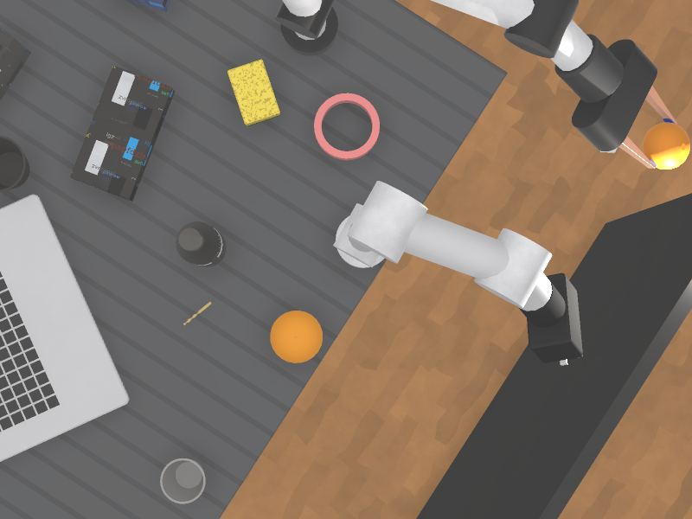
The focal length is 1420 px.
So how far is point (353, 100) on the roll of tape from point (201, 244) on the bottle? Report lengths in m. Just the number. 0.36
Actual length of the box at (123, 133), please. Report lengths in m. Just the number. 0.18
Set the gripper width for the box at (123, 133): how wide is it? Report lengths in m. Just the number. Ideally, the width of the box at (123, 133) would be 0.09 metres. 0.1
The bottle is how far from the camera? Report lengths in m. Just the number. 1.92
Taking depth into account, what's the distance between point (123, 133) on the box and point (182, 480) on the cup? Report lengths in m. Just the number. 0.52
